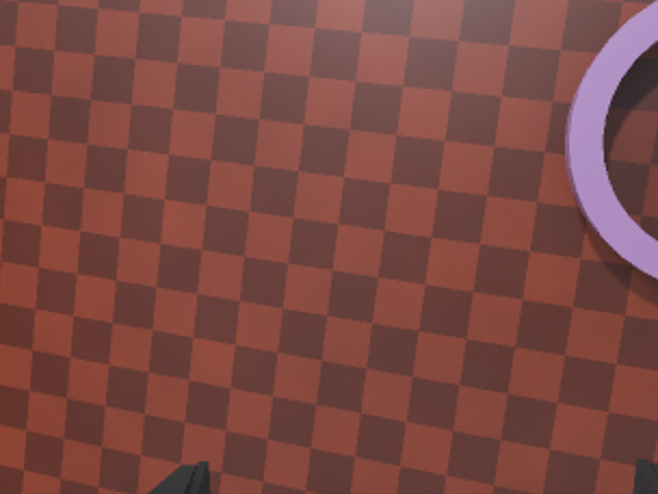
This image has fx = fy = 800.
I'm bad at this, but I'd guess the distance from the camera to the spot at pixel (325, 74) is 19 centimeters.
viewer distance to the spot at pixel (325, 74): 30 centimeters
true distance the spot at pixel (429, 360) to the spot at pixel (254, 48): 13 centimeters
